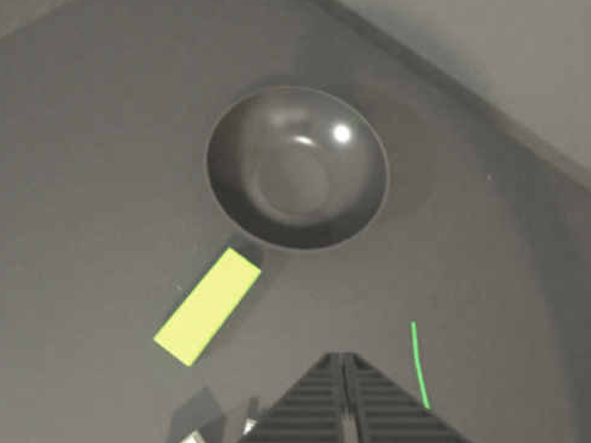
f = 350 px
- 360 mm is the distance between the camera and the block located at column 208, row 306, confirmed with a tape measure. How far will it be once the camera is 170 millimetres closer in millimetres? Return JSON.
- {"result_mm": 190}
